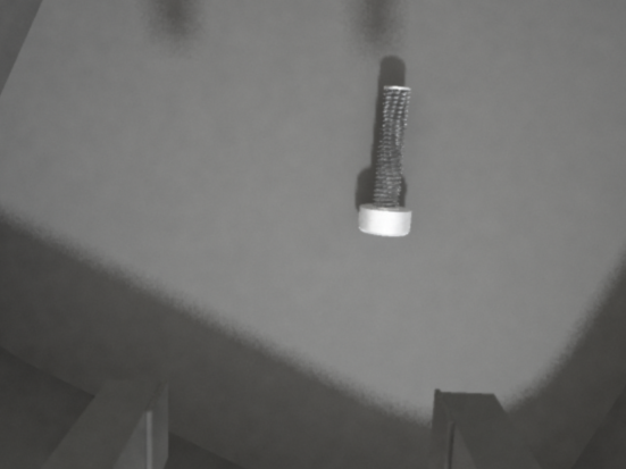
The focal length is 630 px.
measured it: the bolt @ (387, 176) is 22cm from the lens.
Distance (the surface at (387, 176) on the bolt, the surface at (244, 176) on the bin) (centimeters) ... 5.3
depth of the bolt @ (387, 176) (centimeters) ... 22
